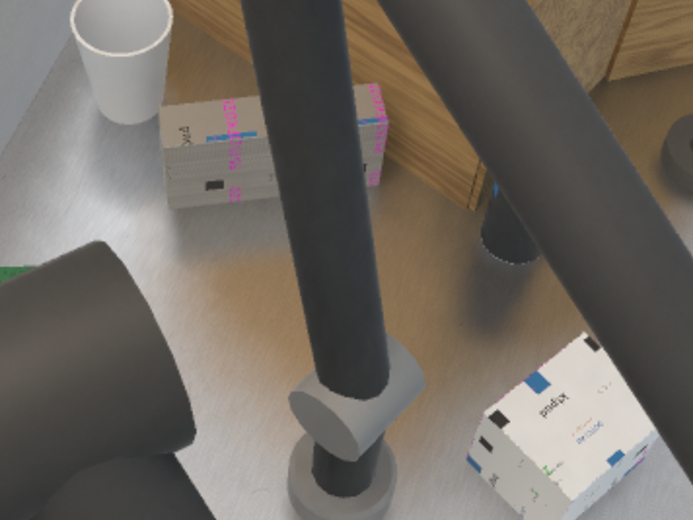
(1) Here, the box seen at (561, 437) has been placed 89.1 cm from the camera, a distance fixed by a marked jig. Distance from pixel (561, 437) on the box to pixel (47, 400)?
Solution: 43.7 cm
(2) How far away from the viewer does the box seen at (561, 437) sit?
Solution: 89.1 cm
